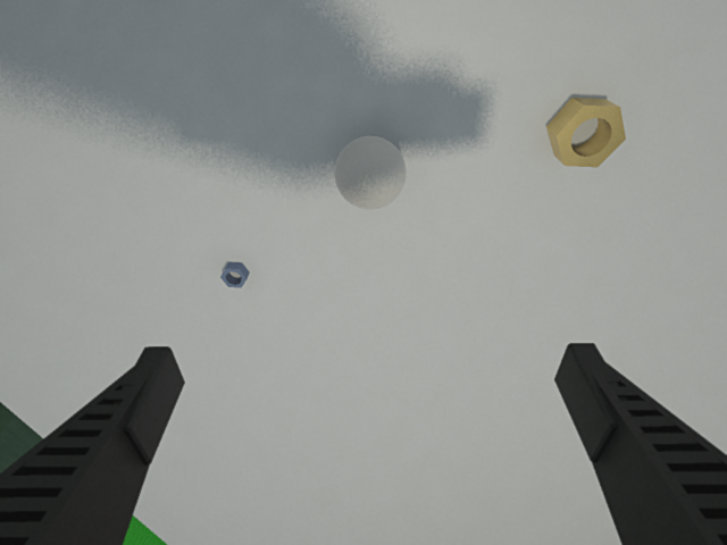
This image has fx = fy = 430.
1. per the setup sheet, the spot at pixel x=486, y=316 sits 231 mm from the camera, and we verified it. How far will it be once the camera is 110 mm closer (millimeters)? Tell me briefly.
Going by the figure you gave, it's 121 mm.
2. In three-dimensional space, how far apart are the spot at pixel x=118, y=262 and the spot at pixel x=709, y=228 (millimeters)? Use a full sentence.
Measured in 3D, the distance from the spot at pixel x=118, y=262 to the spot at pixel x=709, y=228 is 286 mm.
